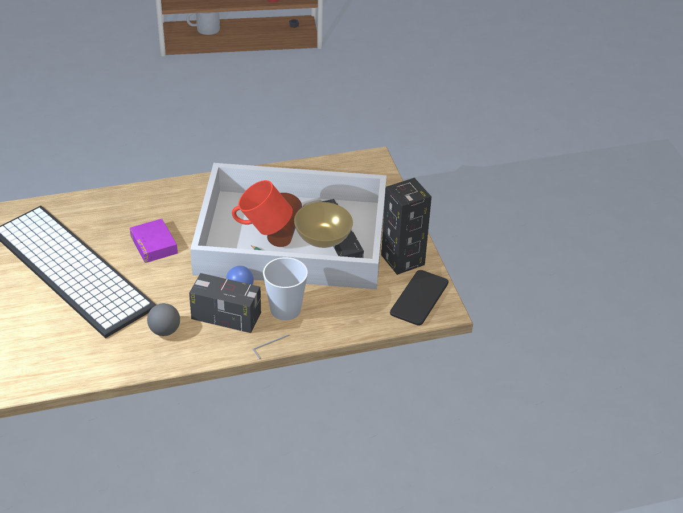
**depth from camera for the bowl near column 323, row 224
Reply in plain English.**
The camera is 2.62m from the bowl near column 323, row 224.

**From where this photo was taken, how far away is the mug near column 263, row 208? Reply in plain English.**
Somewhere near 2.52m.

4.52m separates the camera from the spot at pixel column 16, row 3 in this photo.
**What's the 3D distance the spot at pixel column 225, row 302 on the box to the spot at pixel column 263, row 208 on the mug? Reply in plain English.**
0.24m

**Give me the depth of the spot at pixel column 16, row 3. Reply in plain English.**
According to the information above, 4.52m.

